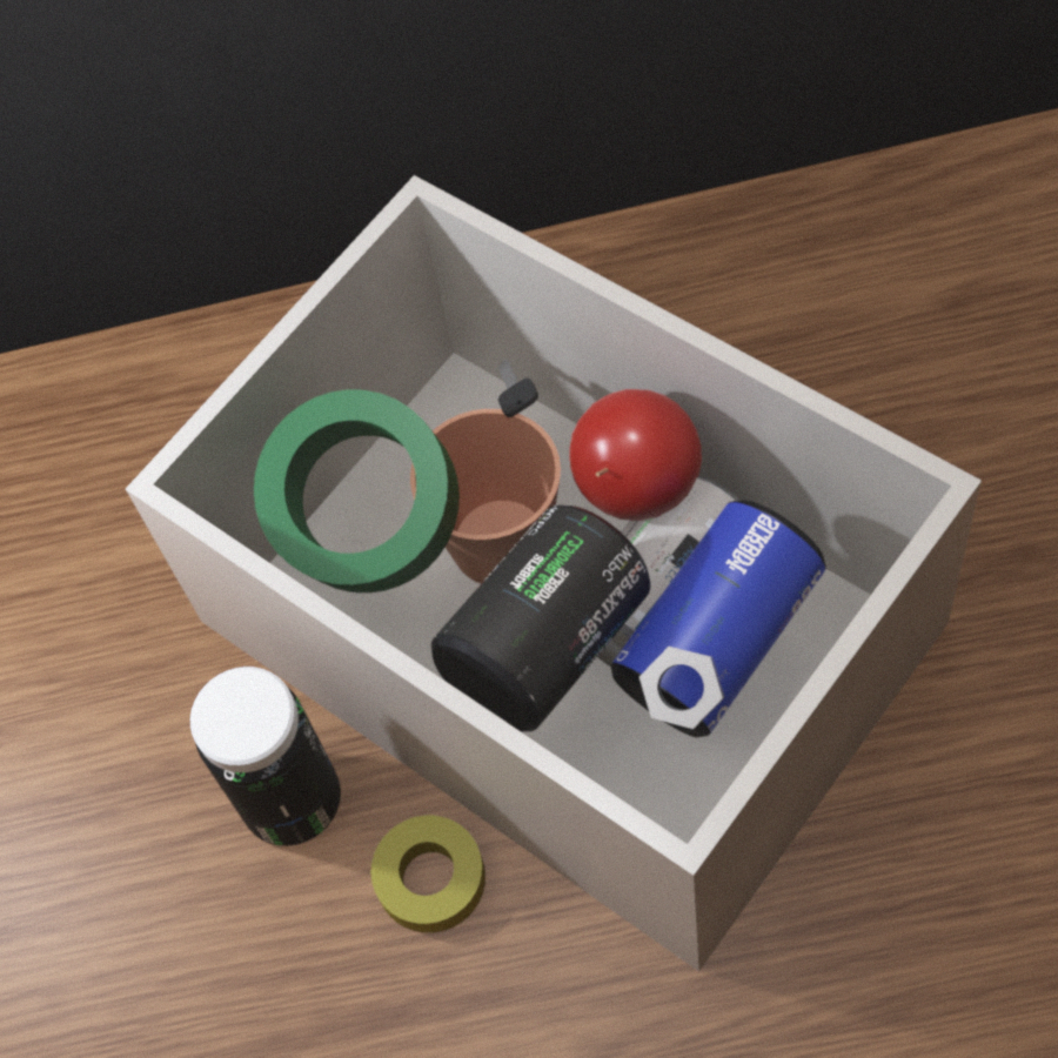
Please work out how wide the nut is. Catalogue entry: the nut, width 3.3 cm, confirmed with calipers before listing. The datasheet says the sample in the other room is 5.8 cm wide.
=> 3.3 cm wide.
